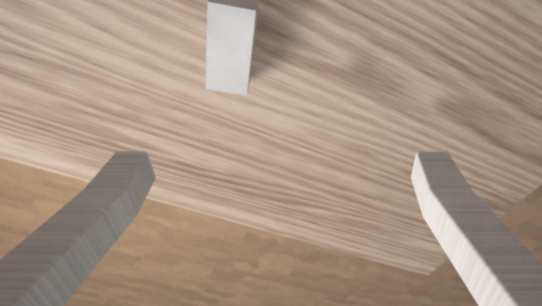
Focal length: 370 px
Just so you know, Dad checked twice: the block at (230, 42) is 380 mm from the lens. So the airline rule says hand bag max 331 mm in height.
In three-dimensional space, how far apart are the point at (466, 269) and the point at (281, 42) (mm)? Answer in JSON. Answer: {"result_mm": 348}
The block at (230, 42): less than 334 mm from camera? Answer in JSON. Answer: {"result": false}
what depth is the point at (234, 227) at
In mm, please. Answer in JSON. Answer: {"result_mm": 2345}
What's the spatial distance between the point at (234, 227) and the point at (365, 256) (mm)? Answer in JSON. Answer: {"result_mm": 1729}
